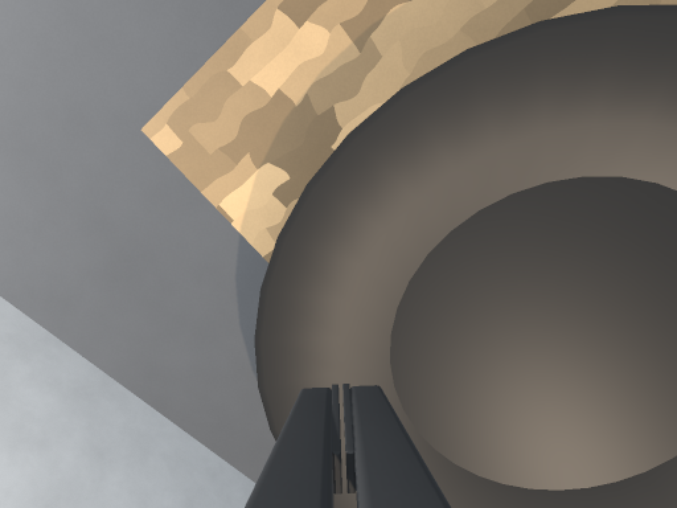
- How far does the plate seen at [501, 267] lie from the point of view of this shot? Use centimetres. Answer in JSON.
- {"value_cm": 19.9}
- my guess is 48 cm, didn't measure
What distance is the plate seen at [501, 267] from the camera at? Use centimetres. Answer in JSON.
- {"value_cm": 19.9}
